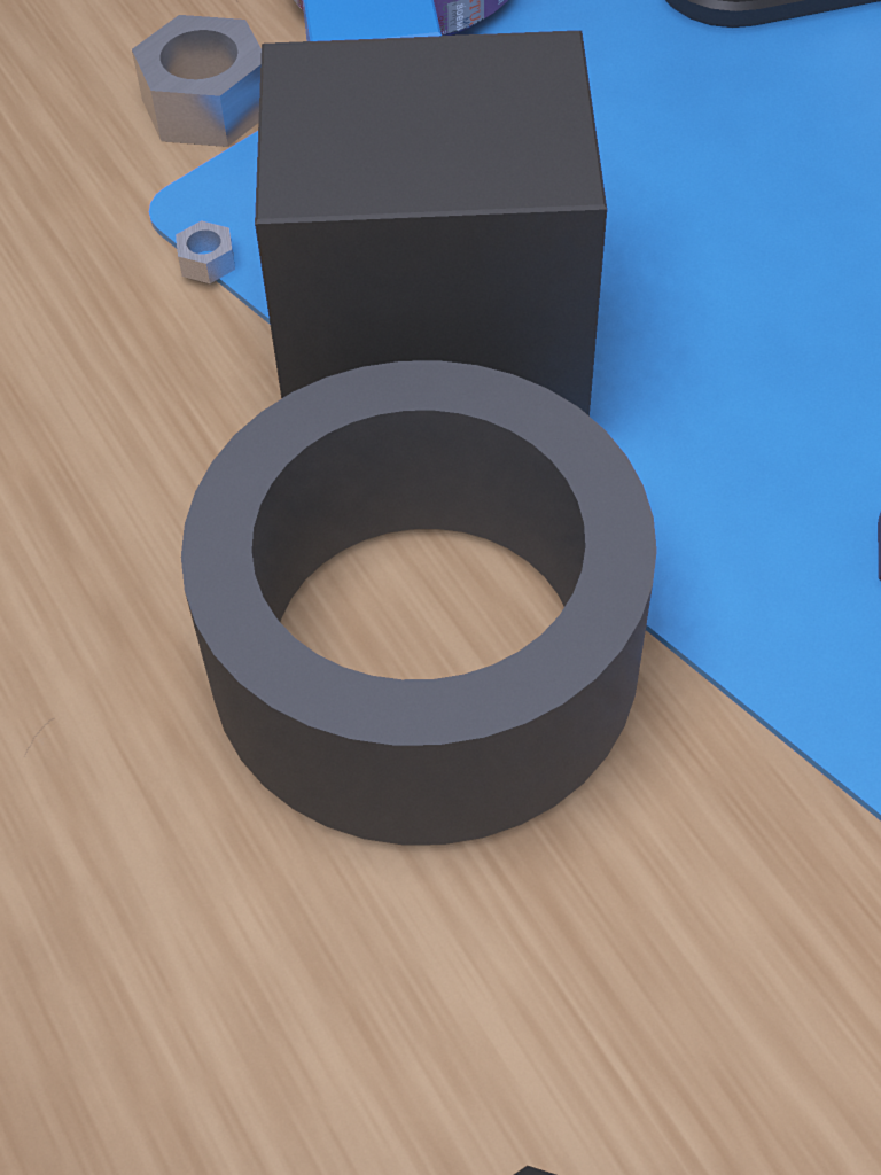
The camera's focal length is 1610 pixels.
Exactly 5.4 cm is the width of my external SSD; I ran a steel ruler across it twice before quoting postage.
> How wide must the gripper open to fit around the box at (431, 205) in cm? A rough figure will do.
8 cm
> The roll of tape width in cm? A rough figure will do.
10 cm
